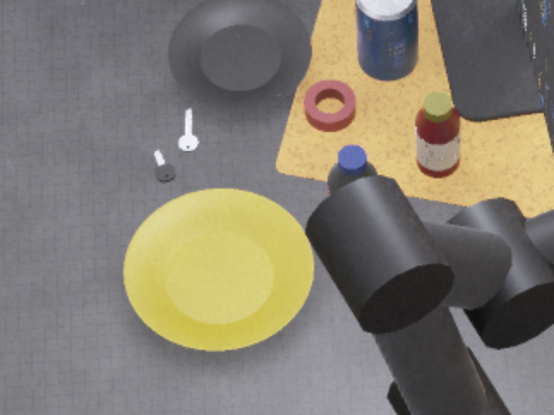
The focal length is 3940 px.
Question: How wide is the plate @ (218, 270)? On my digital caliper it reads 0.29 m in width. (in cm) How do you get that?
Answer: Physical size: about 29.0 cm (your figure)
There's nothing to calculate: the width is 29.0 cm.
